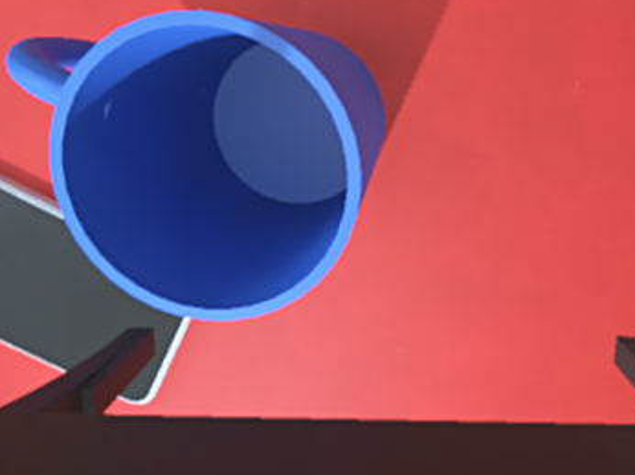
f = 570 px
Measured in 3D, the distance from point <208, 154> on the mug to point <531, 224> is 14 centimetres.
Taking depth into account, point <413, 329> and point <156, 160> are 14 centimetres apart.
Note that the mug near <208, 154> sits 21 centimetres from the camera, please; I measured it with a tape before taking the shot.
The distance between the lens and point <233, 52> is 20 centimetres.
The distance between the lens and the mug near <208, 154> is 21 centimetres.
